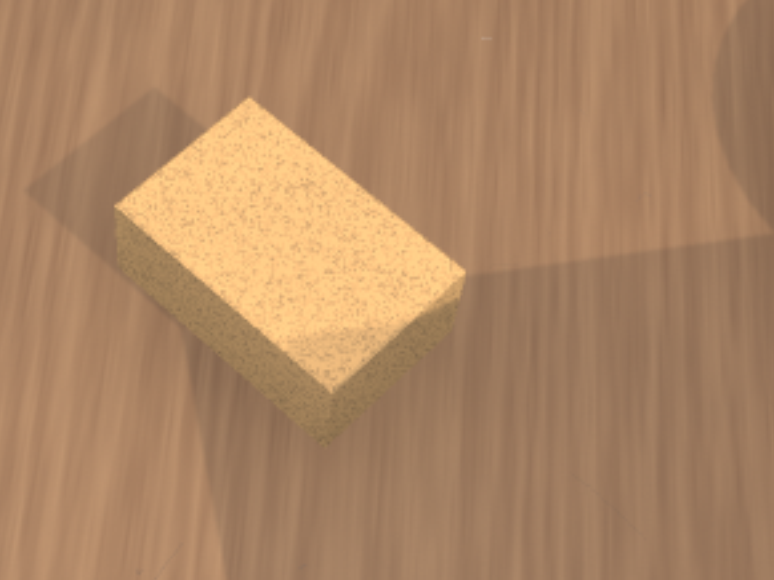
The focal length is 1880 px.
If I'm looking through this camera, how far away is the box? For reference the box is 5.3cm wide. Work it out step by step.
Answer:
Physical size = 5.3 cm (as stated)
Edges: (214, 347), (356, 185)
Size in pixels = sqrt((356 - 214)^2 + (347 - 185)^2) = 215 px
Distance from the camera = focal length * physical size / size in pixels = 1880 * 5.3 / 215 = 46.3 cm
